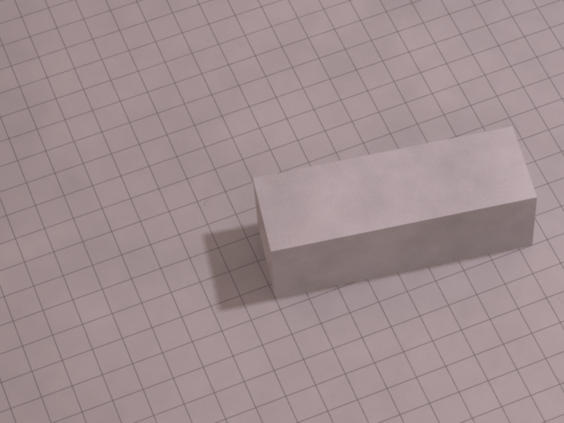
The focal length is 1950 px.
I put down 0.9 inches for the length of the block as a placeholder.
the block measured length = 5.8 inches.
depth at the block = 40.9 inches.
